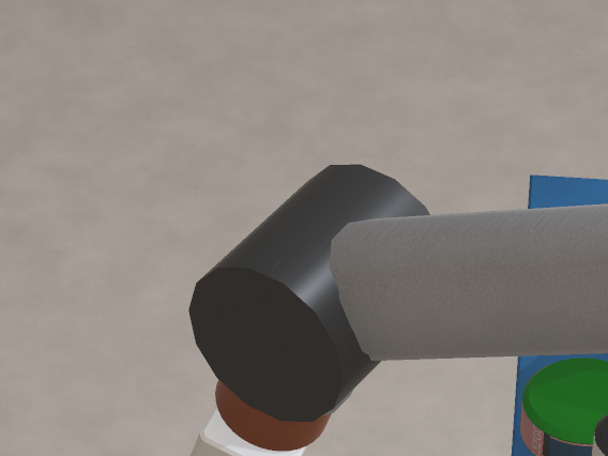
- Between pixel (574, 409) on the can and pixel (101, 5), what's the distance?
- 6.5 feet
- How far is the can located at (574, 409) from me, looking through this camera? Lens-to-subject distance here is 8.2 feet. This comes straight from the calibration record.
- 8.2 feet
